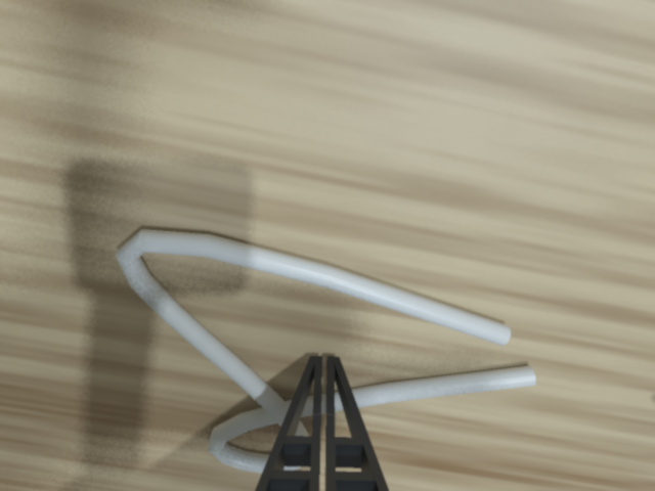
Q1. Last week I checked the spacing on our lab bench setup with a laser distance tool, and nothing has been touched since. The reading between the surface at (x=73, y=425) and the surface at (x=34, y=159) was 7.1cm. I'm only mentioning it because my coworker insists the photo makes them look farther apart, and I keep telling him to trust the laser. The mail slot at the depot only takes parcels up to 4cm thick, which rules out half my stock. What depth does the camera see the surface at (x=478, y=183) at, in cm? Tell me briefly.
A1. The depth of the surface at (x=478, y=183) is 9.3cm.

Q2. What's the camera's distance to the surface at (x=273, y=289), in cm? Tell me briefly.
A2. The surface at (x=273, y=289) sits 10.5cm from the camera.

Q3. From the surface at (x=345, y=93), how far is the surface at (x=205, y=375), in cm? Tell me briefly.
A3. The segment joining the surface at (x=345, y=93) and the surface at (x=205, y=375) has a length of 7.3cm.

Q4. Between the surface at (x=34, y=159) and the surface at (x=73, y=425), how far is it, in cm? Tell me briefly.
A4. The surface at (x=73, y=425) and the surface at (x=34, y=159) are 7.1cm apart.

